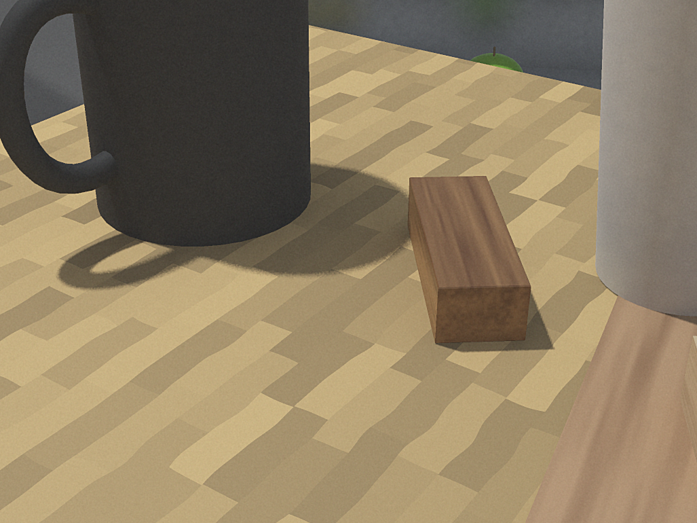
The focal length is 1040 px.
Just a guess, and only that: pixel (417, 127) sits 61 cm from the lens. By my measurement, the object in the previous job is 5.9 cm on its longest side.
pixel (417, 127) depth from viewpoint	44.3 cm
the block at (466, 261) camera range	30.7 cm
